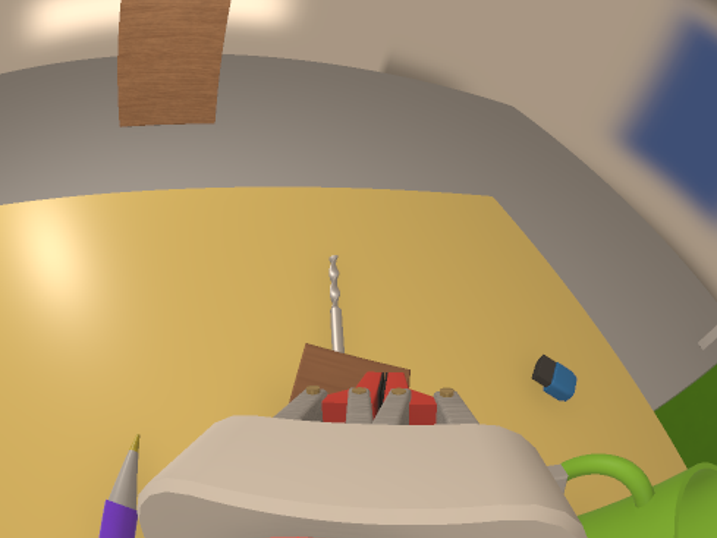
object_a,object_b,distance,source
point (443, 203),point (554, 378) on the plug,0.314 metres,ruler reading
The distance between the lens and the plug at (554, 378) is 0.308 metres.
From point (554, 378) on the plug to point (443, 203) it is 0.314 metres.
